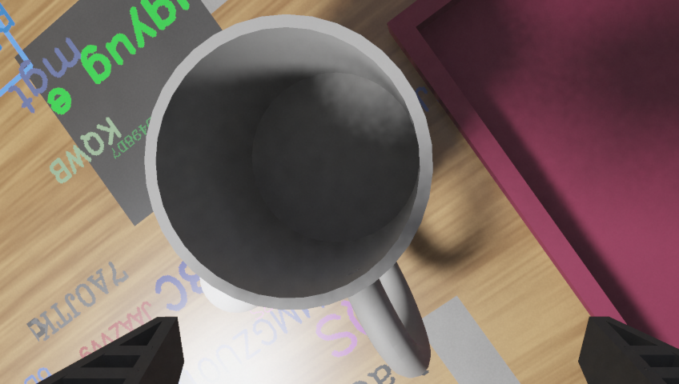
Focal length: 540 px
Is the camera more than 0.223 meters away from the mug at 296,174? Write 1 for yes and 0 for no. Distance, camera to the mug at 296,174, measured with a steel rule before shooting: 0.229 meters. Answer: 1
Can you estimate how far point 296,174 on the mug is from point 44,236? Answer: approximately 0.125 meters
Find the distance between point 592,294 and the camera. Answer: approximately 0.204 meters
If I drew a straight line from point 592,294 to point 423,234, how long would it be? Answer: approximately 0.068 meters
